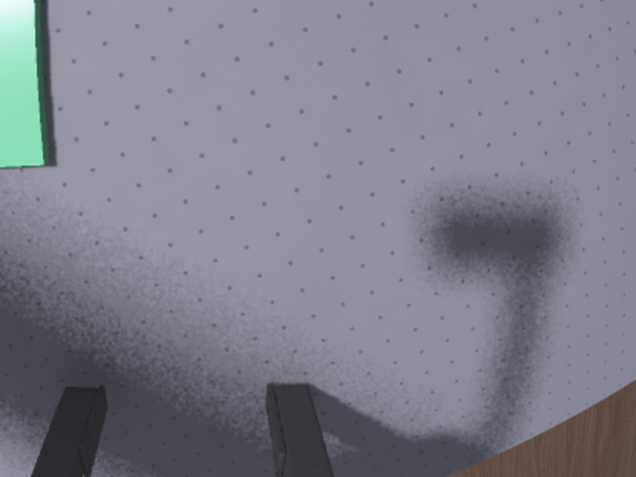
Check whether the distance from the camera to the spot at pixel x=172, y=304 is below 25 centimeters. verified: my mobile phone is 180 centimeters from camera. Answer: yes
